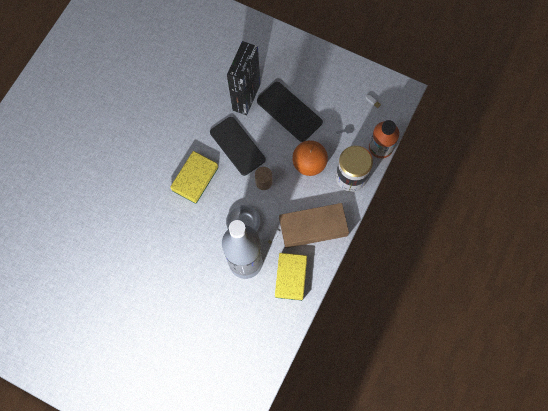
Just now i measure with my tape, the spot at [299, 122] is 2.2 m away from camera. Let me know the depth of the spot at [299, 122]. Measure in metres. Using the given value, 2.2 m.
